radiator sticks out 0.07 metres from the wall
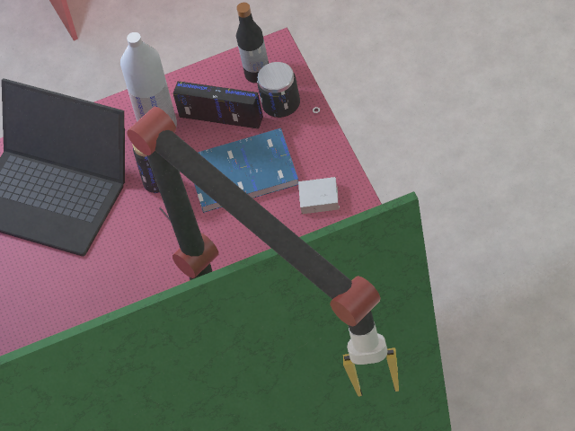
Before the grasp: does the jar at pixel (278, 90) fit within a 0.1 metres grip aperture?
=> Yes
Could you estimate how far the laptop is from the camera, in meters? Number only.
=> 5.53
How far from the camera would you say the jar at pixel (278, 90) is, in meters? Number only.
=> 5.47
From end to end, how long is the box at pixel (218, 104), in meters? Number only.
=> 0.2
